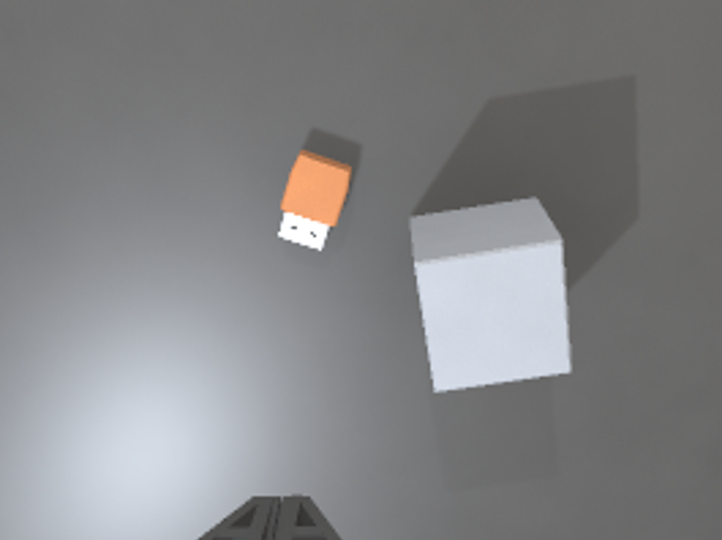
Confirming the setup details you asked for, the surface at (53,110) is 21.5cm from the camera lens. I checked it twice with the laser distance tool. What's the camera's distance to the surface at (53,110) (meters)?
0.215 metres

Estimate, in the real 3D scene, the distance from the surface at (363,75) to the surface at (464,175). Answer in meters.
0.037 metres

